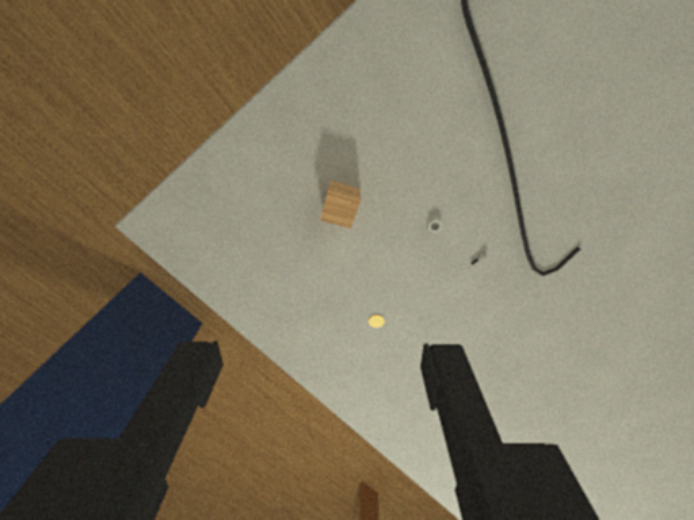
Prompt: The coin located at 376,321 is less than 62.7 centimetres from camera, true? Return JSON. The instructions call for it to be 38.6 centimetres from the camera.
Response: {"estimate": true}

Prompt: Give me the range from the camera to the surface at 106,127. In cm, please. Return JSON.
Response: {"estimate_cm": 124.9}

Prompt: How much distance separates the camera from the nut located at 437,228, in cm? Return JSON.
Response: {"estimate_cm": 40.9}

